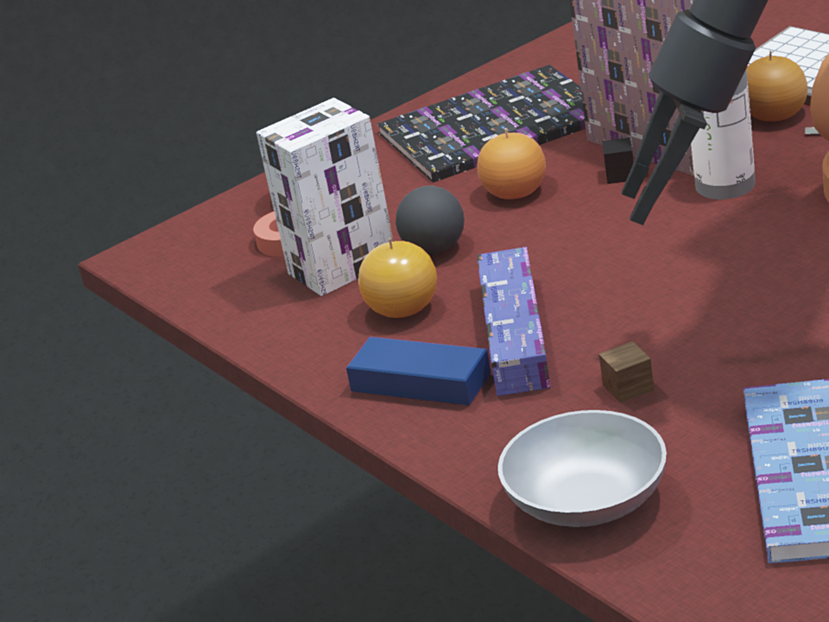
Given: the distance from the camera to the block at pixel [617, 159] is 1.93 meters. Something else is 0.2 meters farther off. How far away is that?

2.13 meters.

